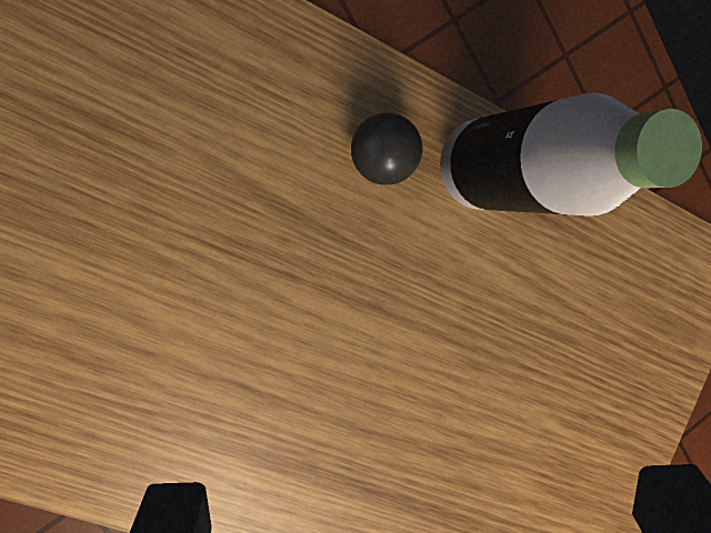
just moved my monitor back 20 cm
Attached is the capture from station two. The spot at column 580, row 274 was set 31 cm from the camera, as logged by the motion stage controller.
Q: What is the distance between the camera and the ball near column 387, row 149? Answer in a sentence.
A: It's 24.8 cm away.
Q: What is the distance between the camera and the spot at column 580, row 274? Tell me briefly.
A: 31 cm, as you mentioned.
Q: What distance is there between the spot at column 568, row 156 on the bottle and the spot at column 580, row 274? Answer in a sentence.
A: I get 12.2 cm.
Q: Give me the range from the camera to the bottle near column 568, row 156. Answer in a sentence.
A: That's 20.2 cm.
